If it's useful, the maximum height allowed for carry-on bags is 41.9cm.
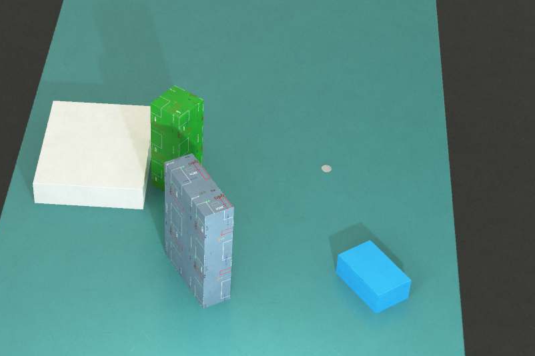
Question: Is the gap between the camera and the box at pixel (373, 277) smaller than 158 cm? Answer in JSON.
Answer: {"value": false}

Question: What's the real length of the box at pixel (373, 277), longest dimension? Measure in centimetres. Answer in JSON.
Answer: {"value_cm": 13}

